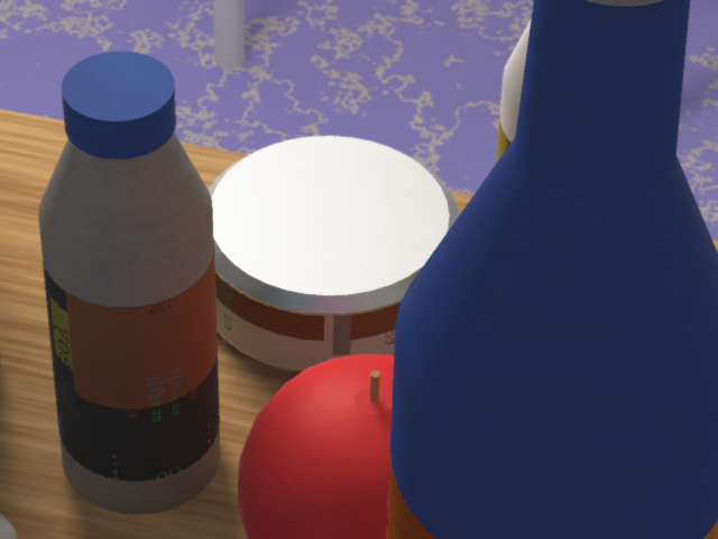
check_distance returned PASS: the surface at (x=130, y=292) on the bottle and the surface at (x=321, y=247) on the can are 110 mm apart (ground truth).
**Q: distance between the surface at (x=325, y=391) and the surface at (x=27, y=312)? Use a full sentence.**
A straight line from the surface at (x=325, y=391) to the surface at (x=27, y=312) would be 154 mm long.

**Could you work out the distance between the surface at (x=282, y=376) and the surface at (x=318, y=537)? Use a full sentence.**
The direct distance between the surface at (x=282, y=376) and the surface at (x=318, y=537) works out to 119 mm.

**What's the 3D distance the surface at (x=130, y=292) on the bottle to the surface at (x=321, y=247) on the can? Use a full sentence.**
A string stretched from the surface at (x=130, y=292) on the bottle to the surface at (x=321, y=247) on the can would measure 110 mm.

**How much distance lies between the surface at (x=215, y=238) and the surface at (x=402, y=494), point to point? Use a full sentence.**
The segment joining the surface at (x=215, y=238) and the surface at (x=402, y=494) has a length of 242 mm.

